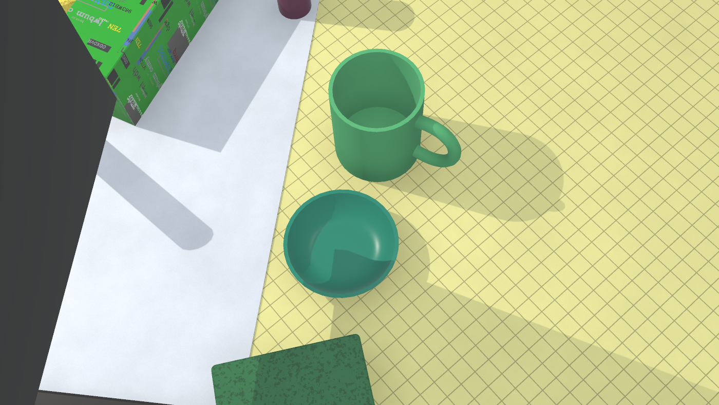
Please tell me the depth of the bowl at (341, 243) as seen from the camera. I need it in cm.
Around 61 cm.
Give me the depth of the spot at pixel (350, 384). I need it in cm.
Close to 54 cm.
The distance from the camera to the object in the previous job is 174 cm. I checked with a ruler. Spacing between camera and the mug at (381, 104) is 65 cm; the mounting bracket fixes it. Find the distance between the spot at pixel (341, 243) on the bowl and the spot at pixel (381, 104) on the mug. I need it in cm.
12 cm
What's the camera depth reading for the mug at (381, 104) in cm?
65 cm from the camera.
